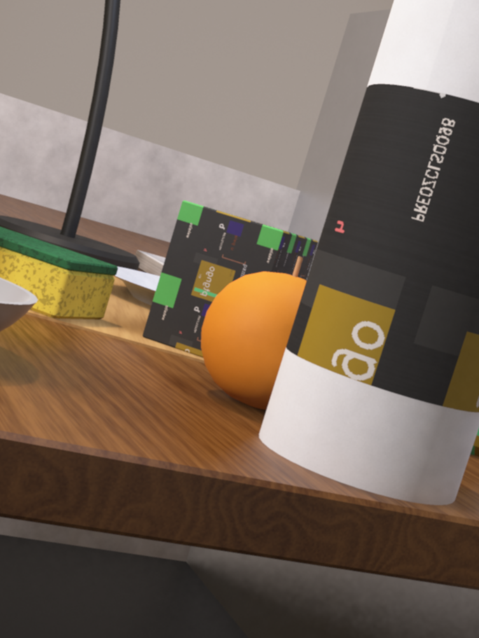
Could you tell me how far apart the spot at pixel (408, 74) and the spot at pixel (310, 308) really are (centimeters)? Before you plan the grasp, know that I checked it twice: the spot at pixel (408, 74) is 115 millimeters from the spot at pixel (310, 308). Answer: 11.5 centimeters
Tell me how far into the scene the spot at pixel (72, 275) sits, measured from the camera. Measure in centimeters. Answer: 69.4 centimeters
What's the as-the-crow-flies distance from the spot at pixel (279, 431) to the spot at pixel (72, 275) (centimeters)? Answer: 24.6 centimeters
